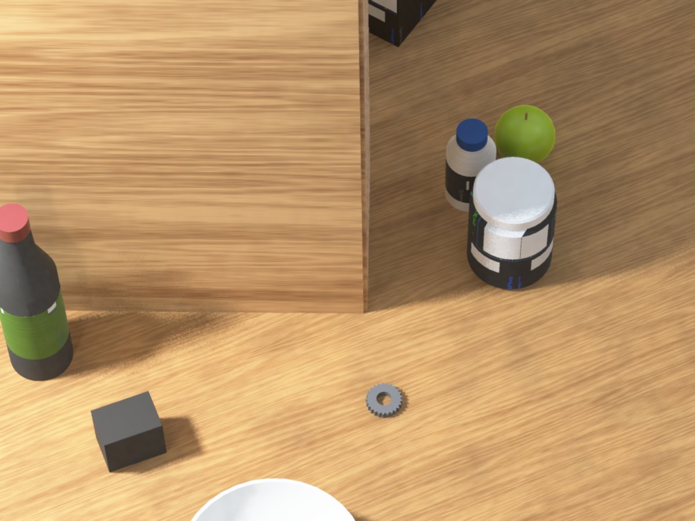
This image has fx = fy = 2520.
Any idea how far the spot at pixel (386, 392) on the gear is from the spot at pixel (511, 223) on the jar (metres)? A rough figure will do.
0.2 m.
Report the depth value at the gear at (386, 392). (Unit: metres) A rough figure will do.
2.3 m.
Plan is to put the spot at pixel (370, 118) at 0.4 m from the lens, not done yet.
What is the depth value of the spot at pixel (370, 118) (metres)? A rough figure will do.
2.5 m.
